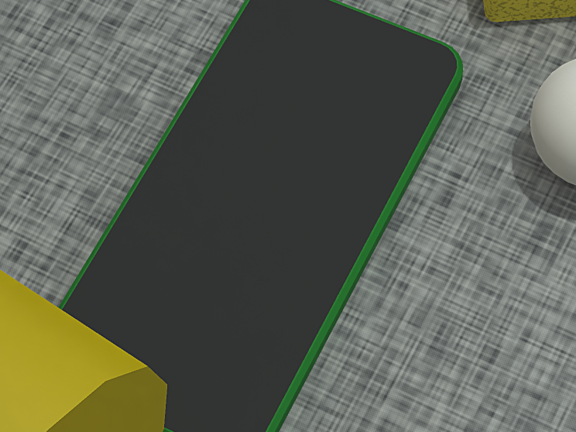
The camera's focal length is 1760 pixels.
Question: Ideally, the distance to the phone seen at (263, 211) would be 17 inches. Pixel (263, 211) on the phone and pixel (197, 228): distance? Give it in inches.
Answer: 0.8

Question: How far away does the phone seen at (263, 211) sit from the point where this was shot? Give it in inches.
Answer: 20.6

